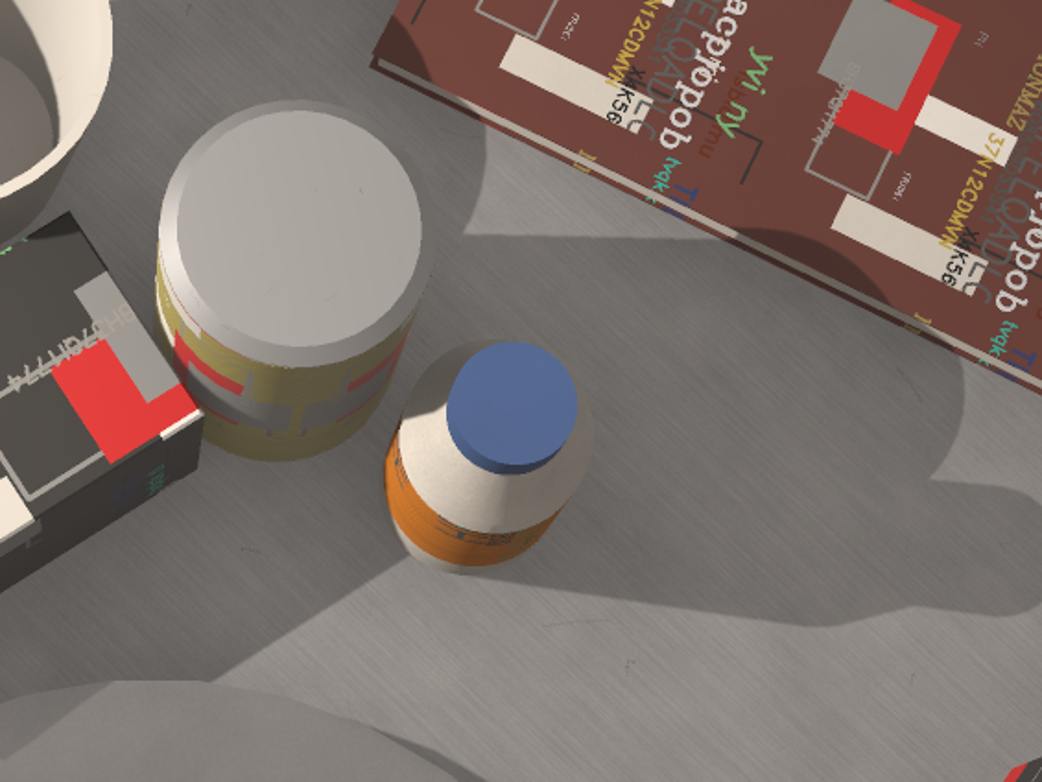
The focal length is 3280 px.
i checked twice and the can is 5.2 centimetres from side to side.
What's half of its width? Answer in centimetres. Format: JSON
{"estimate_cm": 2.6}
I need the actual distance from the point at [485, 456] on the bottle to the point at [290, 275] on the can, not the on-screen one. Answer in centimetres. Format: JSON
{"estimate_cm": 5.2}
